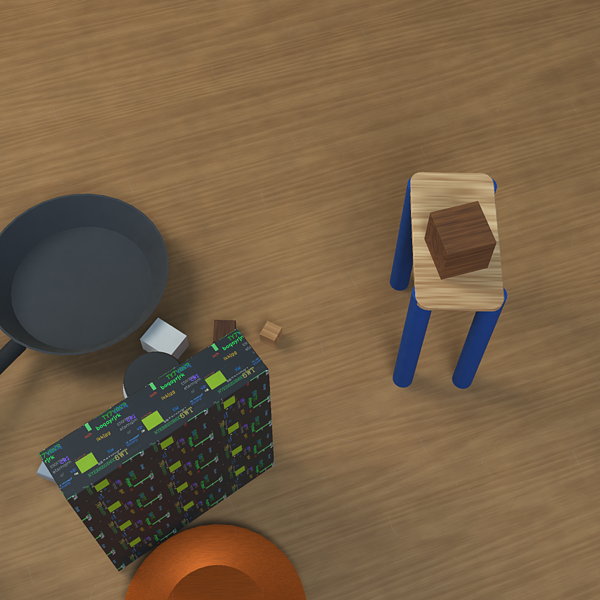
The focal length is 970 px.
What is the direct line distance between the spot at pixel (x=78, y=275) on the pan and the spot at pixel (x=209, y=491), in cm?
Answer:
37.2 cm.
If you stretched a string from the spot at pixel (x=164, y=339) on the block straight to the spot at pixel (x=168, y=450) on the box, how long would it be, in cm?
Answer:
31.9 cm.
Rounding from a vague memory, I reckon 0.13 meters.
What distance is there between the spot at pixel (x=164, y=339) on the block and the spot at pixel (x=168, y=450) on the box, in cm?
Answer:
31.9 cm.
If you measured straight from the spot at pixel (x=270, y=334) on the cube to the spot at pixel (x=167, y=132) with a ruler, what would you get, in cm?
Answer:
37.1 cm.
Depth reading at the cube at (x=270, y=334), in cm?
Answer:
123.4 cm.
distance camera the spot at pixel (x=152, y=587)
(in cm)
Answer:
109.6 cm.
